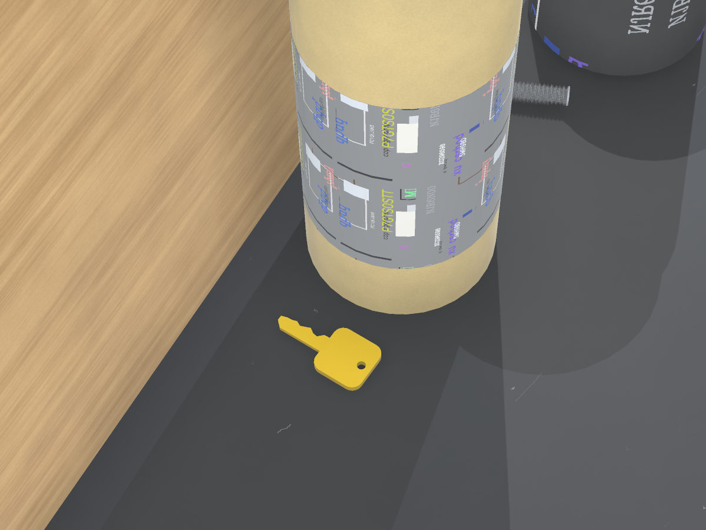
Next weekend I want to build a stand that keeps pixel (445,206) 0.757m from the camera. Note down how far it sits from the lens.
Roughly 0.67m from the viewpoint.
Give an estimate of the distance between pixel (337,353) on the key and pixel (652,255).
roughly 0.153m
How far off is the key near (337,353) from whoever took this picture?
It's 0.727m away.
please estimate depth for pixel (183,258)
Somewhere near 0.701m.
